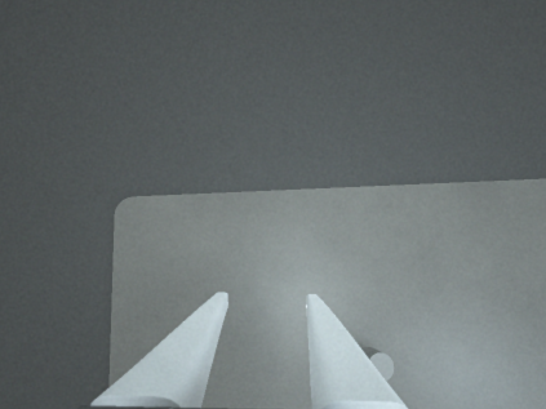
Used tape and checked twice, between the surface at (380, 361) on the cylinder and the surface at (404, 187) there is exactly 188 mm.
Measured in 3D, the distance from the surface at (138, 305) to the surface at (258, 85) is 271 mm.
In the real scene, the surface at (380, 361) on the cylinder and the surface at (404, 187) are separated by 188 mm, point to point.
